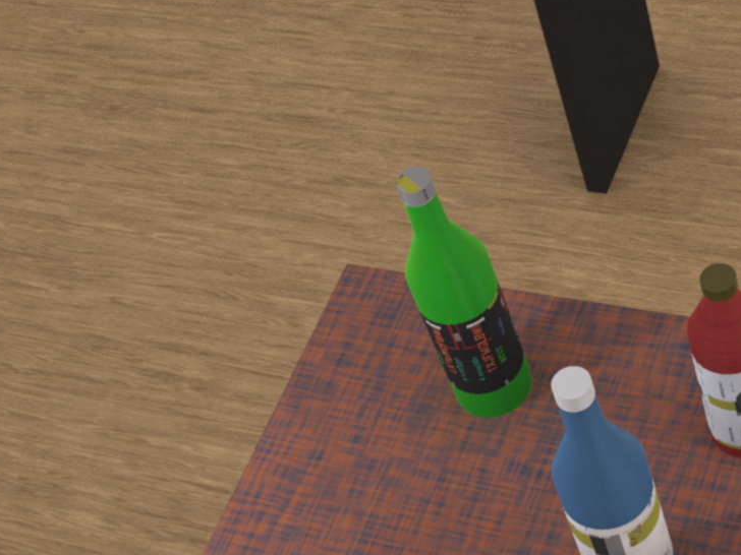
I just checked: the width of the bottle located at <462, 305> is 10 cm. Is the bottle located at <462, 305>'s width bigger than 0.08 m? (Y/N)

Y

